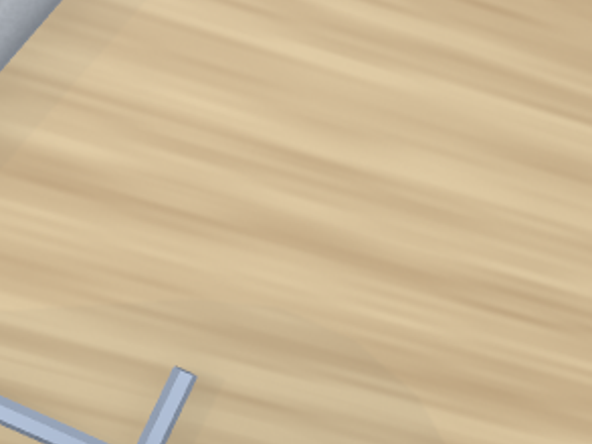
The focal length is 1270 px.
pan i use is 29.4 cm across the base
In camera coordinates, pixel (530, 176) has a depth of 22 cm.
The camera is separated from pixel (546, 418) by 22.2 cm.
